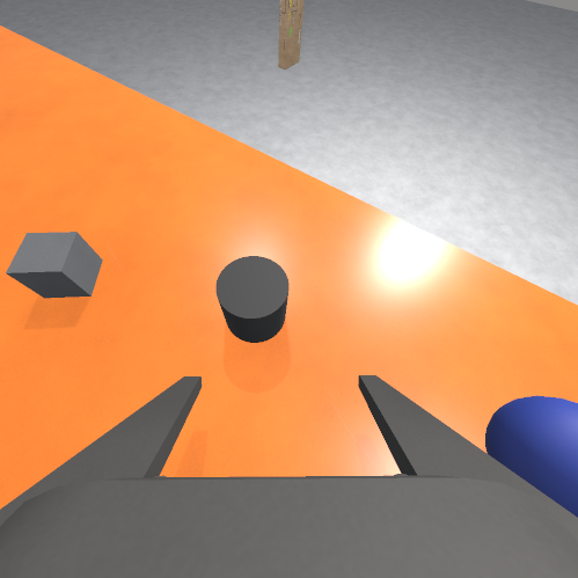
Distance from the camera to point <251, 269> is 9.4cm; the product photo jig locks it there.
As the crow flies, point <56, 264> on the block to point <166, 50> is 183.3cm.
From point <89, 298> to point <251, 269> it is 7.4cm.
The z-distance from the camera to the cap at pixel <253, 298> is 8.8cm.
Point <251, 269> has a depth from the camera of 9.4cm.
